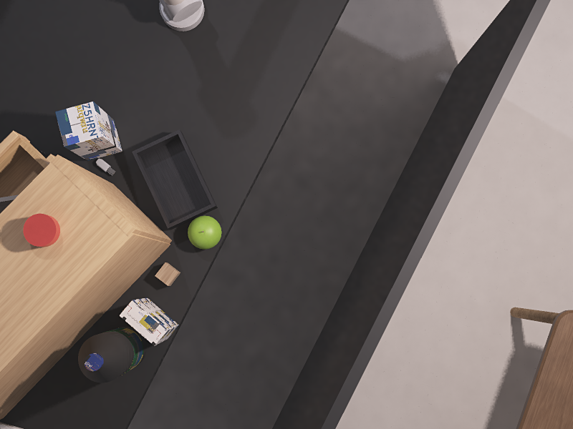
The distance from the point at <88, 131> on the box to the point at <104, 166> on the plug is 0.2m.
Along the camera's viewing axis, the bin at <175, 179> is 1.88m out.
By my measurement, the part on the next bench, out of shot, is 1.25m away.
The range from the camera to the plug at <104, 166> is 1.87m.
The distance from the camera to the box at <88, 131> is 1.68m.
